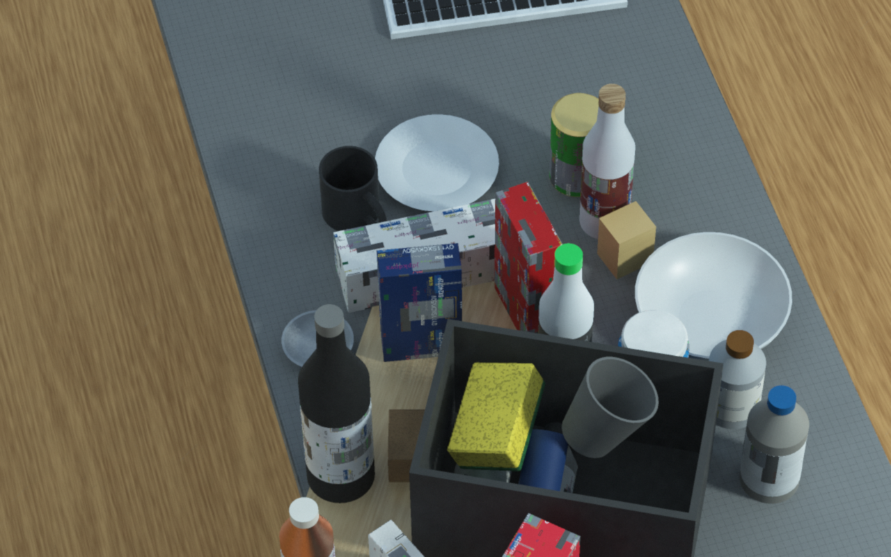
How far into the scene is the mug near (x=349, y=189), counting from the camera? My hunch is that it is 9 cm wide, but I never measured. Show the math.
Physical size ≈ 6.9 cm
Opposite edges: (320, 192), (378, 182)
Apparent size = √((378 − 320)² + (192 − 182)²) = 59 px
Focal length ≈ 2750 px
Depth = focal length × physical size ÷ apparent size = 2750 × 6.9 ÷ 59 = 321.6 cm
